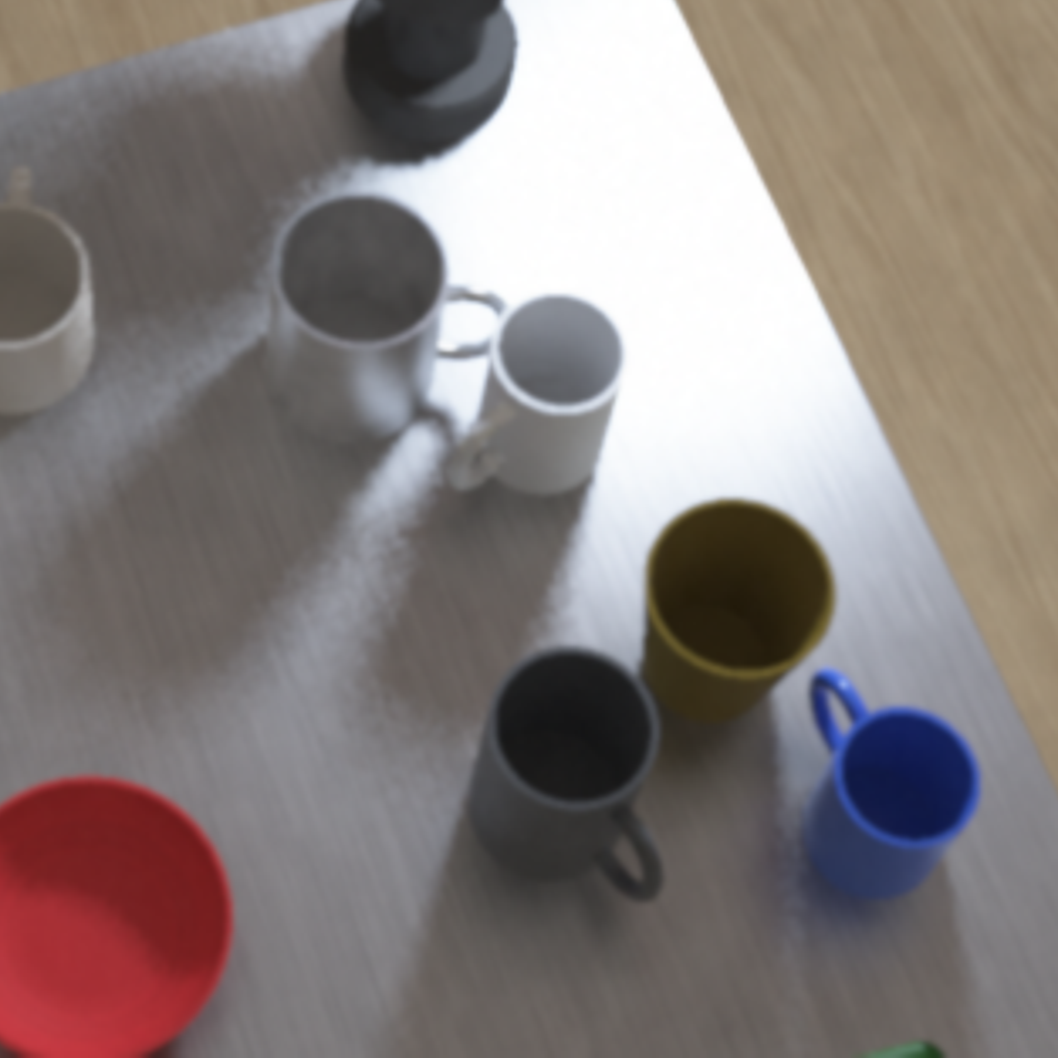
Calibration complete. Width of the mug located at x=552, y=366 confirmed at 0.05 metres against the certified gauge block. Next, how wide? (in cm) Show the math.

True size = 5.0 cm (as stated)
No estimate is needed, so the answer is 5.0 cm.
